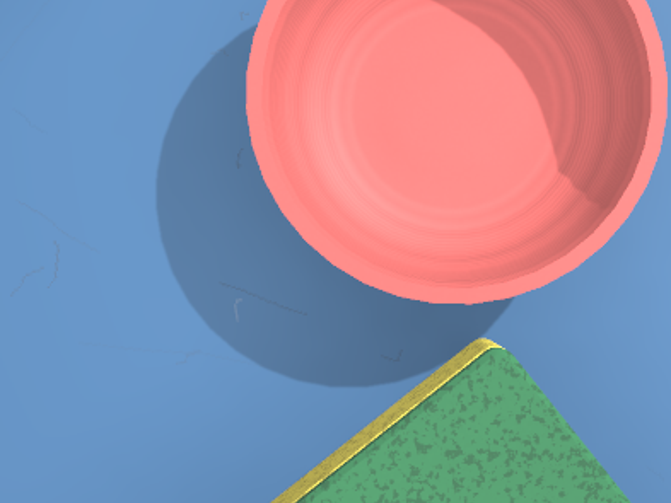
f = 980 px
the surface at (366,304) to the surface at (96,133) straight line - 66 mm.
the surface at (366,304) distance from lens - 204 mm.
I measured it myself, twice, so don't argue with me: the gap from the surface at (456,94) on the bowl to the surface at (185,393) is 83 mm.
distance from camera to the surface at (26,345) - 208 mm.
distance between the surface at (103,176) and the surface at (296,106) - 44 mm.
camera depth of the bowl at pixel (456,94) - 199 mm.
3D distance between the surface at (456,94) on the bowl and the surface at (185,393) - 83 mm.
